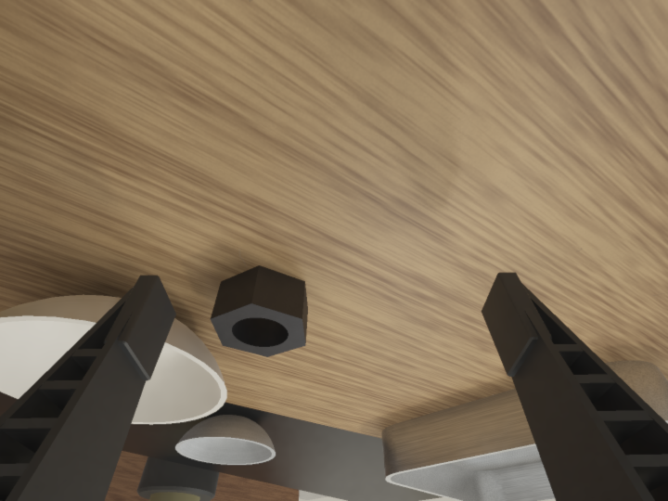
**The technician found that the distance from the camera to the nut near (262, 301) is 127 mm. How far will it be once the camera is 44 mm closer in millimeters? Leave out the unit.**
83

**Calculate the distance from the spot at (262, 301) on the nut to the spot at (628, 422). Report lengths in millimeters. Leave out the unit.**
102

